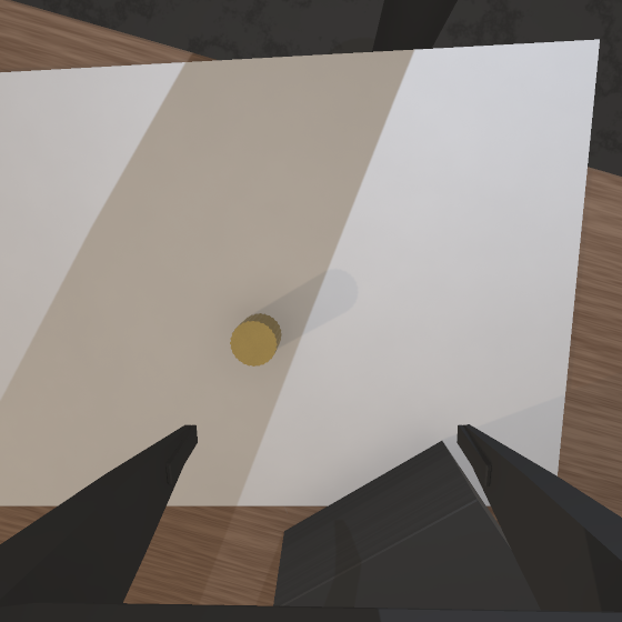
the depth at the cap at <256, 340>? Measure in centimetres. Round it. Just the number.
25

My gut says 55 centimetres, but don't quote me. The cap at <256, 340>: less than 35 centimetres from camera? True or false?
true

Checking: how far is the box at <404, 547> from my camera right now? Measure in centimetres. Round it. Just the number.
23

